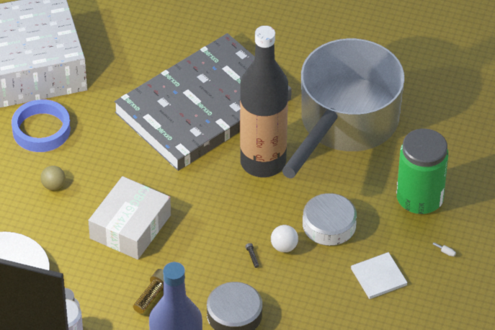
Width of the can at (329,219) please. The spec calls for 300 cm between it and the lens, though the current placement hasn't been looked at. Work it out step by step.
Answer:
Depth ≈ 341.8 cm
Endpoints: (303, 219), (356, 219)
Span in the image = 356 - 303 = 53 px
Focal length ≈ 2160 px
True span = depth * span in the image / focal length = 341.8 * 53 / 2160 = 8.4 cm
